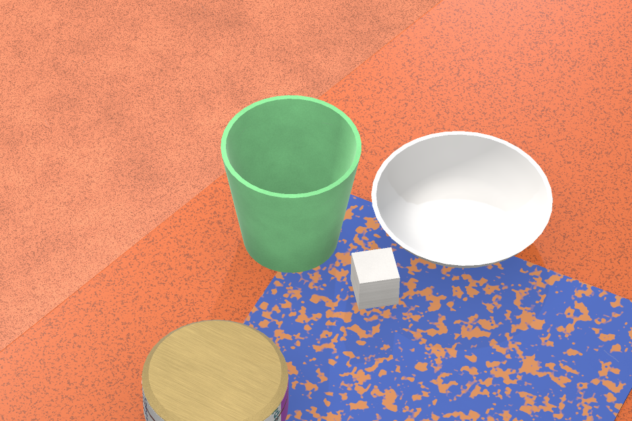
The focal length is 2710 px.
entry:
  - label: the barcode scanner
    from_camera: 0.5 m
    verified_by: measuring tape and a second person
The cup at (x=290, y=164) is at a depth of 1.7 m.
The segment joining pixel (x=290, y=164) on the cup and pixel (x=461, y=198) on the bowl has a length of 0.1 m.
